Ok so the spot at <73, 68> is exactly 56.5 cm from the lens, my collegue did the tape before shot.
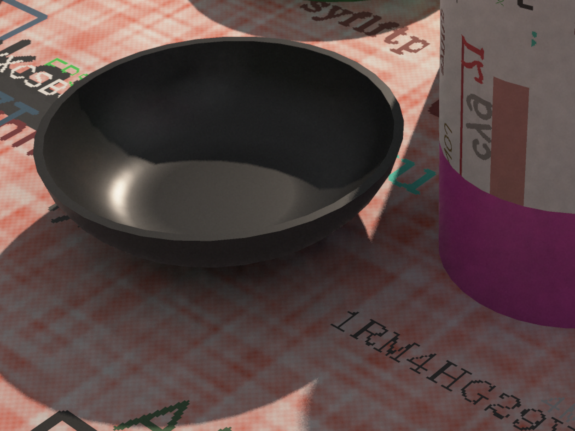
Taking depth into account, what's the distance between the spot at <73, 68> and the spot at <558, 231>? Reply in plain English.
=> 22 cm
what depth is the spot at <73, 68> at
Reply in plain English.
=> 56.5 cm, going by the figure you gave.
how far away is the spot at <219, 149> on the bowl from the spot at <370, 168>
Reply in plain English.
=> It comes to 5.8 cm.
